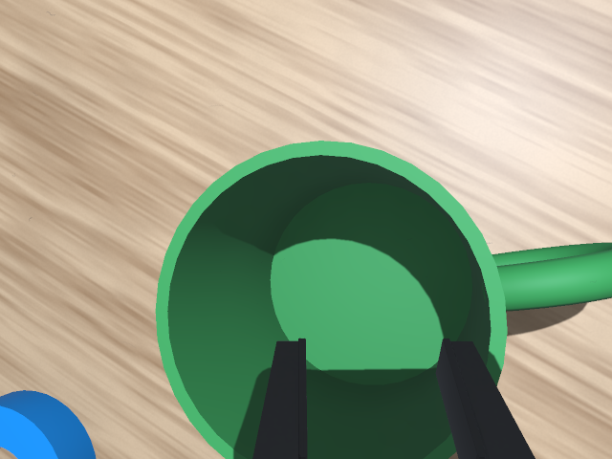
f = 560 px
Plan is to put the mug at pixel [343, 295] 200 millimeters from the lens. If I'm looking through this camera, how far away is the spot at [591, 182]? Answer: The spot at [591, 182] sits about 176 millimeters away.
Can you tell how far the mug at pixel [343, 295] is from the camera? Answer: Around 192 millimeters.
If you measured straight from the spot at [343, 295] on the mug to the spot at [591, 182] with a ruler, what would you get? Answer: Just about 87 millimeters.
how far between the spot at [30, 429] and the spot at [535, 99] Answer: Around 212 millimeters.
